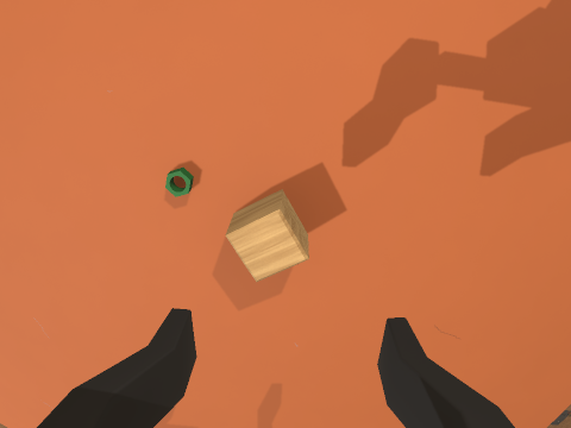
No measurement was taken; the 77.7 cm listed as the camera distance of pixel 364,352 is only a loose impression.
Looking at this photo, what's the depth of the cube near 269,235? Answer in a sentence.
The range from the camera to the cube near 269,235 is 17.9 cm.

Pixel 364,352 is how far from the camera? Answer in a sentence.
The camera sees pixel 364,352 at a depth of 24.4 cm.

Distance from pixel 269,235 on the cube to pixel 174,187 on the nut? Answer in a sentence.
Measured in 3D, the distance from pixel 174,187 on the nut to pixel 269,235 on the cube is 6 cm.

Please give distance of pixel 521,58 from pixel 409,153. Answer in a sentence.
The distance from pixel 521,58 to pixel 409,153 is 8.2 cm.

